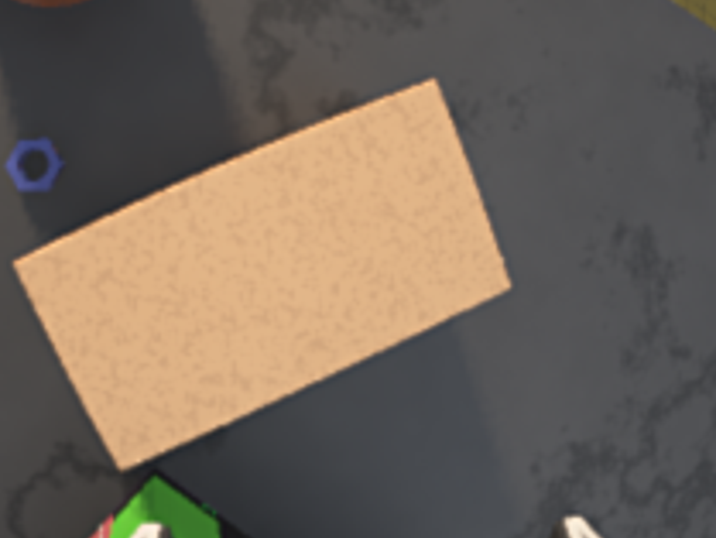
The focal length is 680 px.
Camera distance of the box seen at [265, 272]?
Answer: 20 cm
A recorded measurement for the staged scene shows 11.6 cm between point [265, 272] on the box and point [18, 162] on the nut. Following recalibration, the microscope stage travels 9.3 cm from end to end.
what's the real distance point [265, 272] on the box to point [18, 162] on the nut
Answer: 11.6 cm
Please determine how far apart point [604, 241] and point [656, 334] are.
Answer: 6 cm
